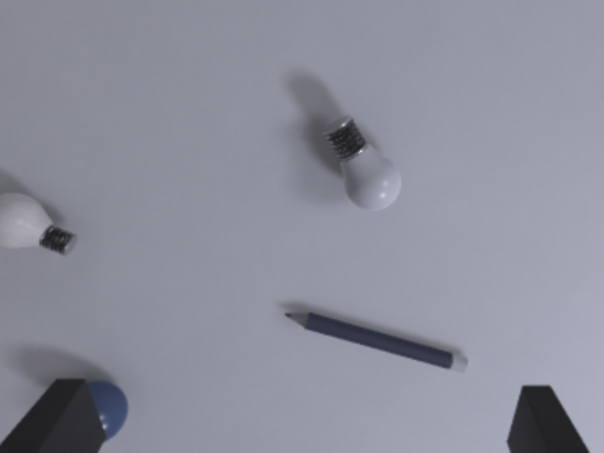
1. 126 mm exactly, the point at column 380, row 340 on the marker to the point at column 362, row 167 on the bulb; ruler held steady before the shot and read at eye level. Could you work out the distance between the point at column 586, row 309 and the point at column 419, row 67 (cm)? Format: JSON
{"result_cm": 18.9}
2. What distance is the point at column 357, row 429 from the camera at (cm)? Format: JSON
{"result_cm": 35.3}
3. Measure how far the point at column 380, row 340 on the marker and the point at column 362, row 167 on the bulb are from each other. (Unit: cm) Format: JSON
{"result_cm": 12.6}
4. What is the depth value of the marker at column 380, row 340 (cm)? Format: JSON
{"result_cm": 29.8}
